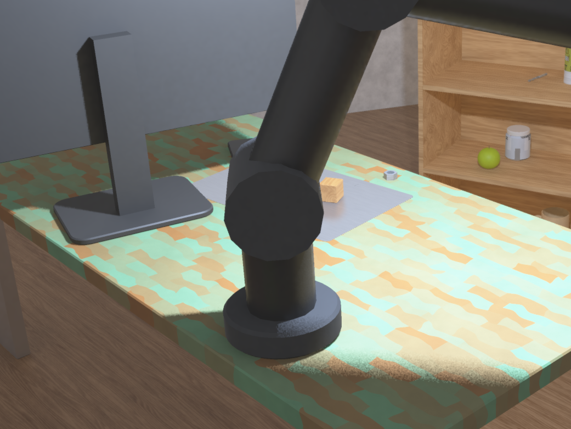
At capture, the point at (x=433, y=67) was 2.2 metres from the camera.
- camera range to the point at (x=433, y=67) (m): 2.2
